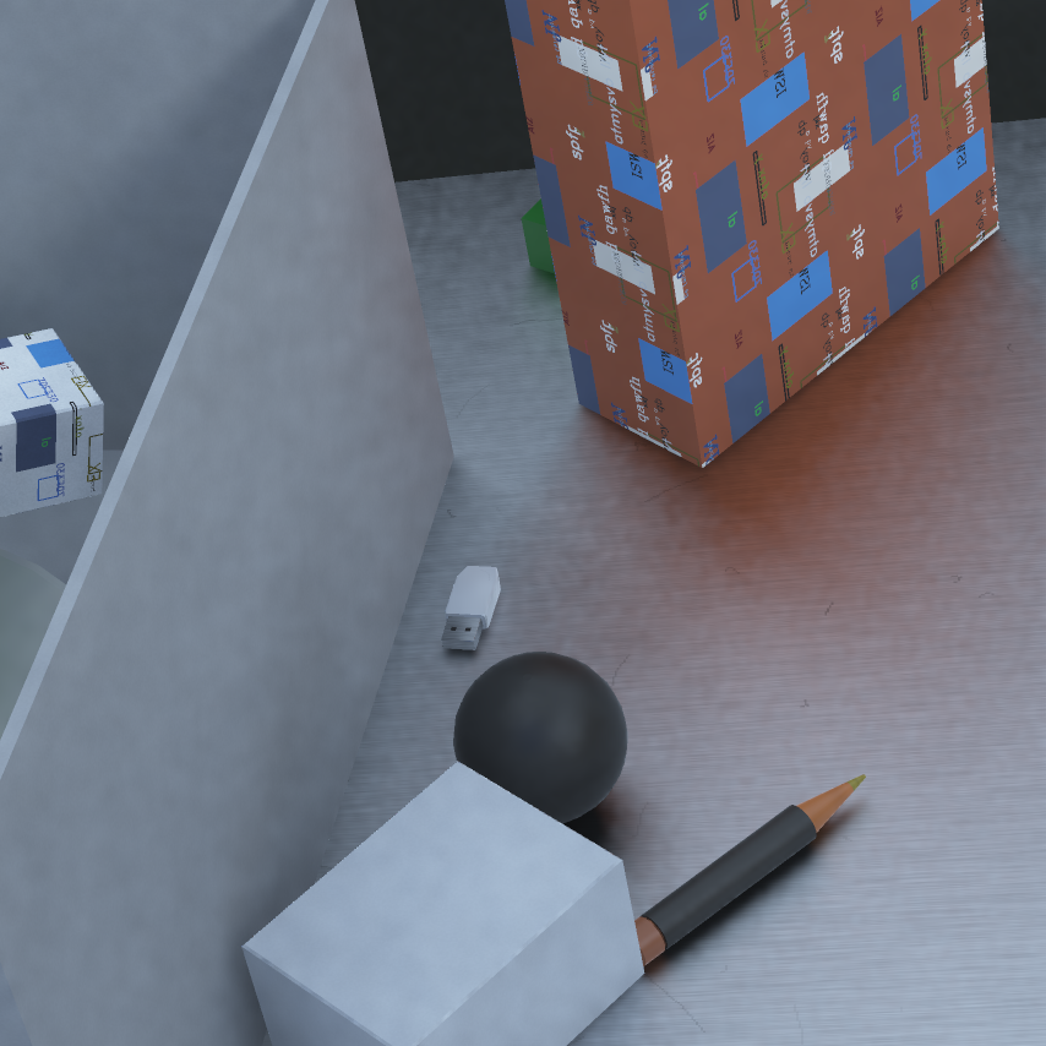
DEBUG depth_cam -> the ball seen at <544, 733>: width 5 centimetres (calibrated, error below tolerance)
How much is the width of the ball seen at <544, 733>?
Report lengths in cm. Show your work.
Physical size = 5.0 cm (from the question)
There's nothing to calculate: the width is 5.0 cm.
